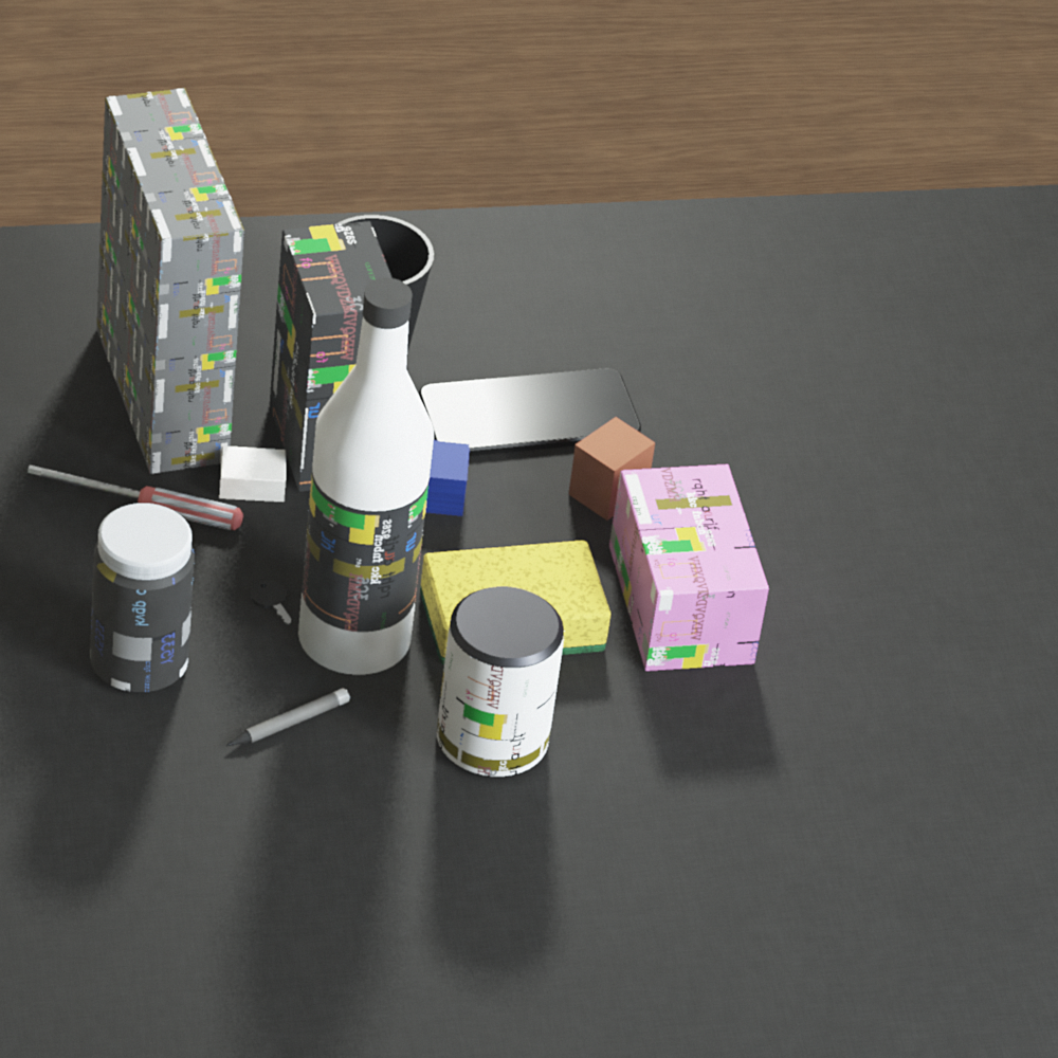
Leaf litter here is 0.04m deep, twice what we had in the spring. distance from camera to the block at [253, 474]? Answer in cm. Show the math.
Actual span ≈ 4.4 cm
Endpoints: (221, 472), (285, 475)
Span in the image = √((285 − 221)² + (475 − 472)²) = 64 px
Focal length ≈ 4170 px
Depth = focal length × actual span / span in the image = 4170 × 4.4 / 64 = 286.7 cm
